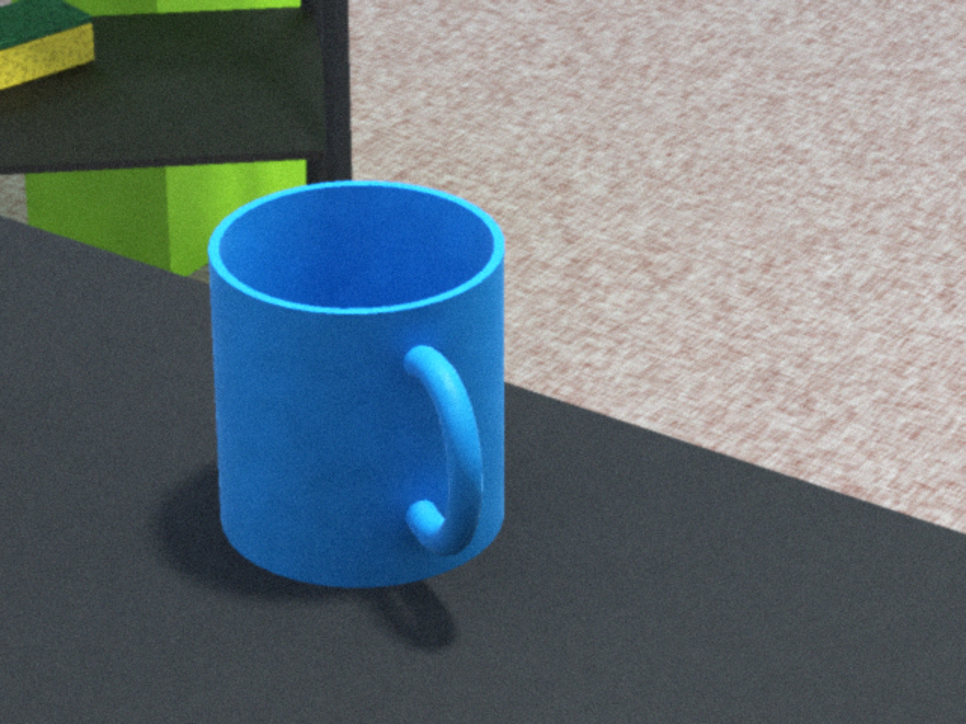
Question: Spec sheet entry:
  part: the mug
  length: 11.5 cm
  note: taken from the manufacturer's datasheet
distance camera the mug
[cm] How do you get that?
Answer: Real span = 11.5 cm (from the question)
Edges: (356, 181), (356, 585)
Span in pixels = 585 − 181 = 404 px
Focal length ≈ 3320 px
Depth = focal length × real span ÷ span in pixels = 3320 × 11.5 ÷ 404 = 94.5 cm
